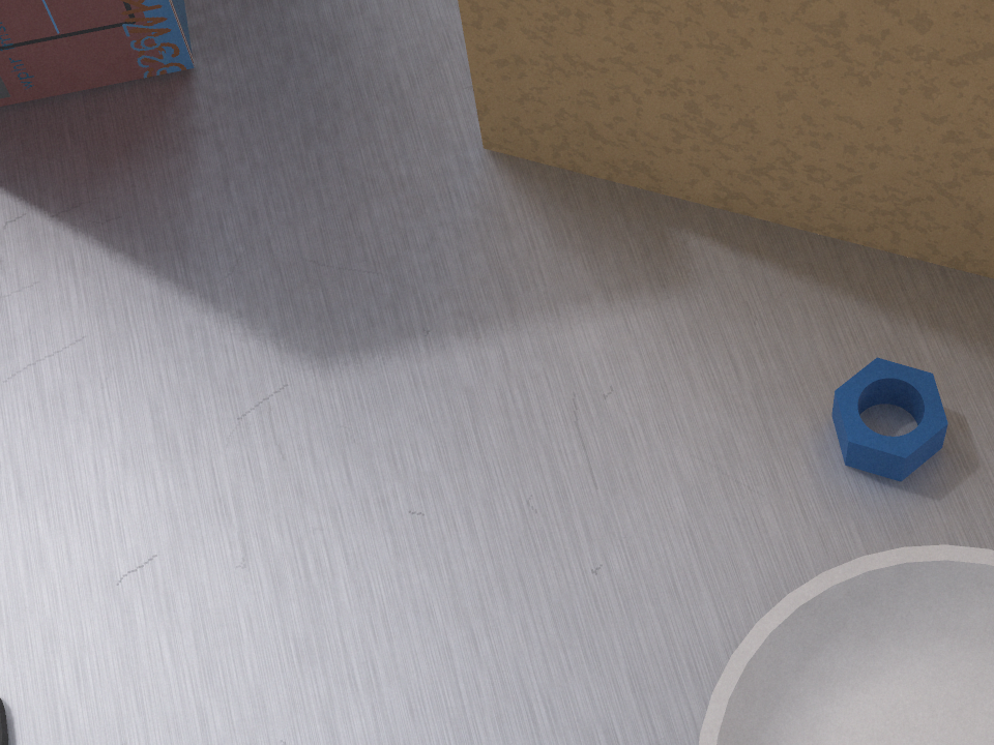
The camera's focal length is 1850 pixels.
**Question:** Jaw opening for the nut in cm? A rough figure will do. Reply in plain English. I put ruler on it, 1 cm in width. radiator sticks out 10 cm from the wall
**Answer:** 1 cm wide.

